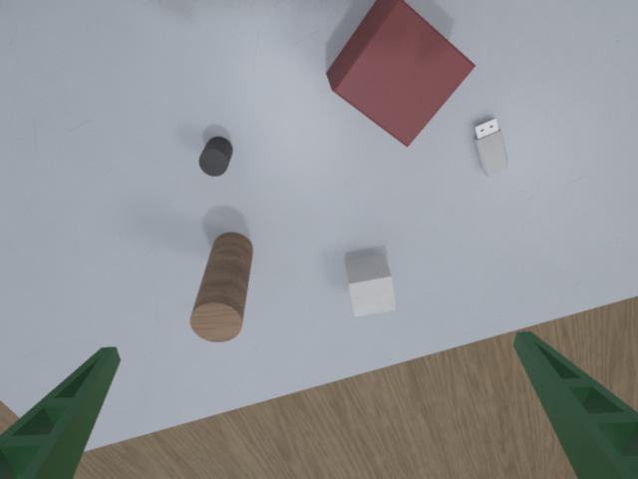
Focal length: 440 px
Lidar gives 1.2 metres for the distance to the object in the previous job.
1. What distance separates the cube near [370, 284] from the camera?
0.319 metres
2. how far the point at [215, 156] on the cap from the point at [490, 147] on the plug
0.181 metres
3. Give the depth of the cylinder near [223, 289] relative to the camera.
0.267 metres
